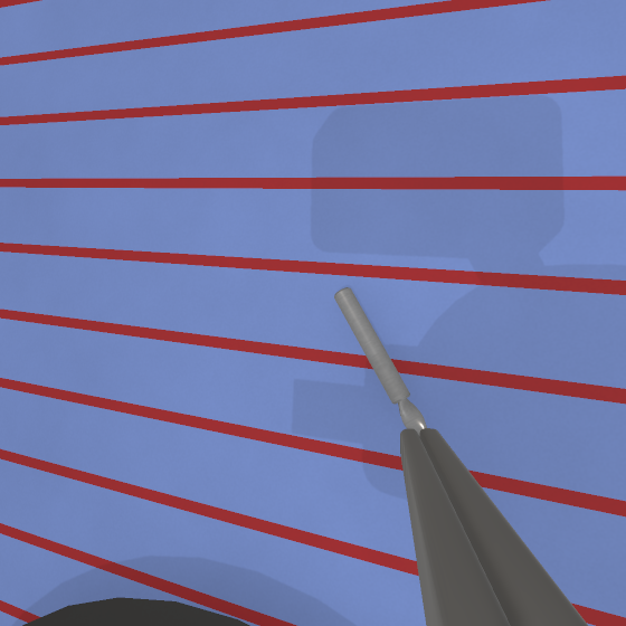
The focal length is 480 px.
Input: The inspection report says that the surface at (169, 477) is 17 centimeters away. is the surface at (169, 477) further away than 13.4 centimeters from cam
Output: Yes
